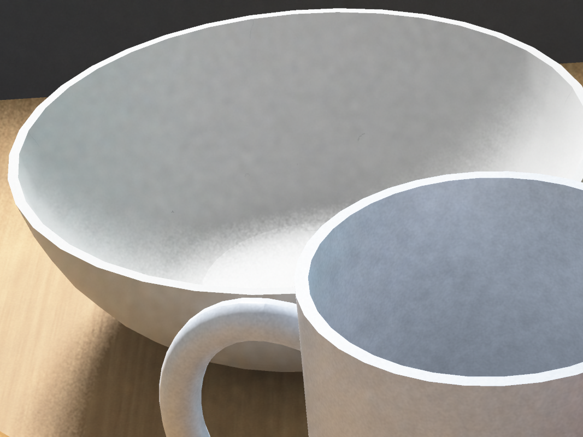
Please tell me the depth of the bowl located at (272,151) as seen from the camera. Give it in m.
0.588
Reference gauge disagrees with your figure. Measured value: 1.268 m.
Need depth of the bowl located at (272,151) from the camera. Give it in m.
1.268
